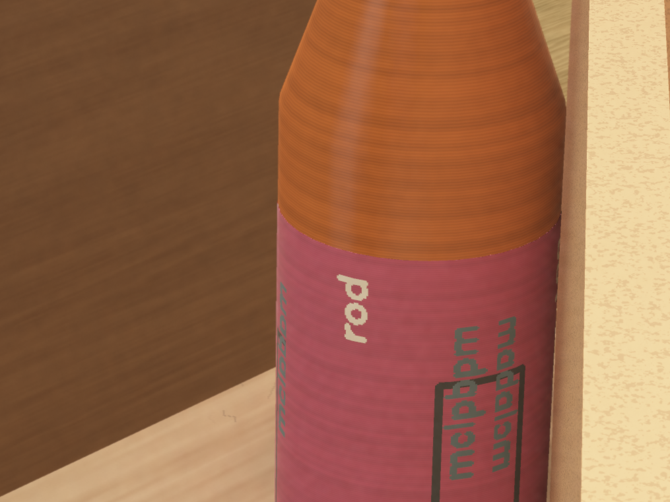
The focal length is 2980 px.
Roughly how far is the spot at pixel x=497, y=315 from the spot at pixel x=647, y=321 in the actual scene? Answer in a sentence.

Going straight from the spot at pixel x=497, y=315 to the spot at pixel x=647, y=321 covers 27.9 cm.

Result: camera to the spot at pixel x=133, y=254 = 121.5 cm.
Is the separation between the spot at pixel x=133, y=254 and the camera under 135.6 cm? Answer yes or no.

yes

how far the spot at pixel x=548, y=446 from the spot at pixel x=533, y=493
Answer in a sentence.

The straight-line distance between the spot at pixel x=548, y=446 and the spot at pixel x=533, y=493 is 1.2 cm.

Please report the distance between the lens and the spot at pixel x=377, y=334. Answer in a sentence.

The spot at pixel x=377, y=334 is at a depth of 61.2 cm.

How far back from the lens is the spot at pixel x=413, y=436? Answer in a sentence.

The distance from the camera to the spot at pixel x=413, y=436 is 62 cm.

